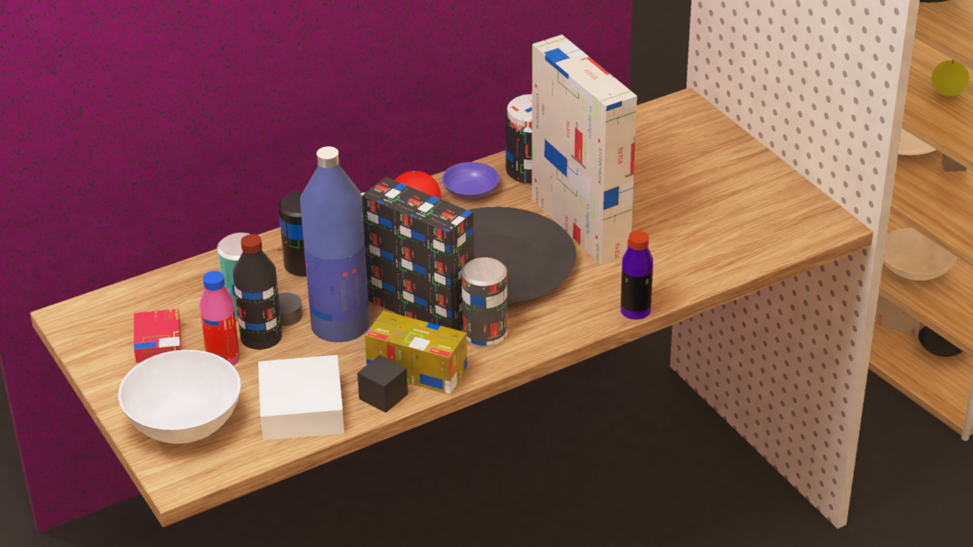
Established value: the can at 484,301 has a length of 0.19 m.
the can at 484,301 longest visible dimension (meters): 0.19
